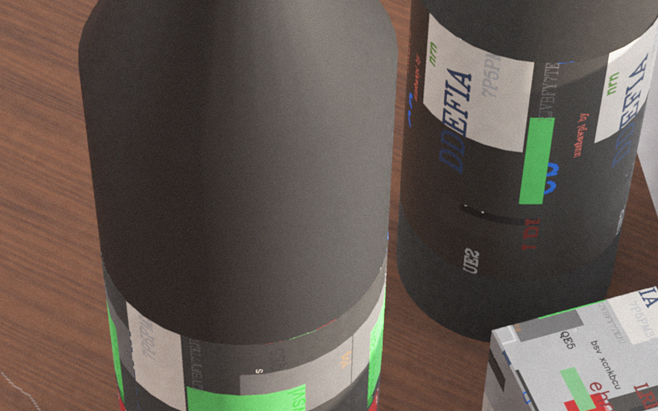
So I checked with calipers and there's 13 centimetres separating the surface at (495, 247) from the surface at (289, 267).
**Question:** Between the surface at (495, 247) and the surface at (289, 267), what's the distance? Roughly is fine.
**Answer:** 13 centimetres

